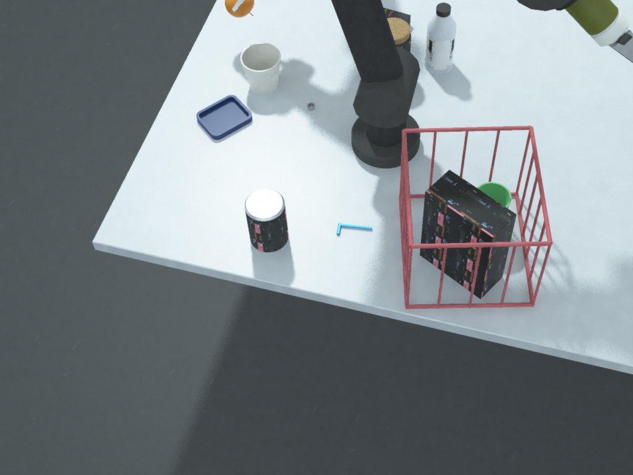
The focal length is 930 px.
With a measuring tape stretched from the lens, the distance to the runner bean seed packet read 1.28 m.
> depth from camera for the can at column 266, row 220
1.68 m
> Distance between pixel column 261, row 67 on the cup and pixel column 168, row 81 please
1.09 m
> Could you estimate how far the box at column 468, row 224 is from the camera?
1.55 m
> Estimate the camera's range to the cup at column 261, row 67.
2.01 m
